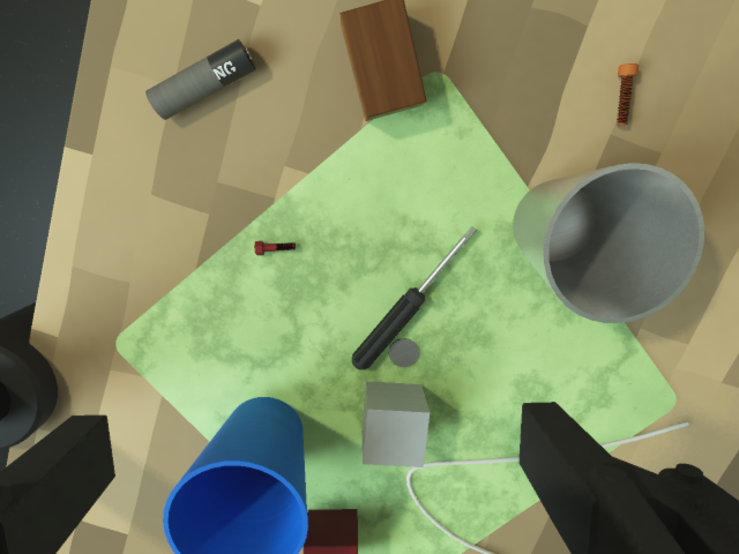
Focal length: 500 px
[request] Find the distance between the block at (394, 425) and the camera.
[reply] I'd estimate 354 mm.
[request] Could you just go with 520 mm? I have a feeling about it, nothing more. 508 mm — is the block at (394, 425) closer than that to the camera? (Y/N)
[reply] Y
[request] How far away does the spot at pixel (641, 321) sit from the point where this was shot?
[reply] I'd estimate 391 mm.
